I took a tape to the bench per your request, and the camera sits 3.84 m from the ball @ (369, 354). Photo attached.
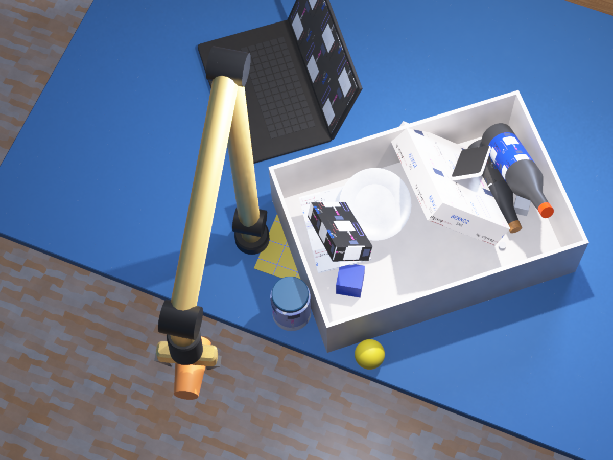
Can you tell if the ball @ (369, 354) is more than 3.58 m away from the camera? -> yes
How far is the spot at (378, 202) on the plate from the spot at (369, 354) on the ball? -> 0.47 m
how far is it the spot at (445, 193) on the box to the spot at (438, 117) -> 0.32 m
